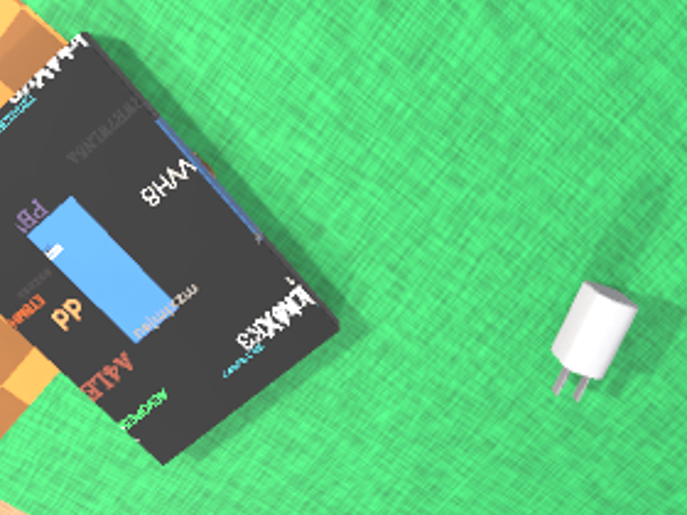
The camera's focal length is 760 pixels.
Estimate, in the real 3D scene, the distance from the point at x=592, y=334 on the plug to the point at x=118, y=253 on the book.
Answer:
Roughly 9.6 inches
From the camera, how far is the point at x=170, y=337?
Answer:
Roughly 15.4 inches
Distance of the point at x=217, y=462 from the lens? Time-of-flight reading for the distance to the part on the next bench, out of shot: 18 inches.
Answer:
Roughly 17 inches
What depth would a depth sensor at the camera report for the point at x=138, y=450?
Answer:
Roughly 16.8 inches
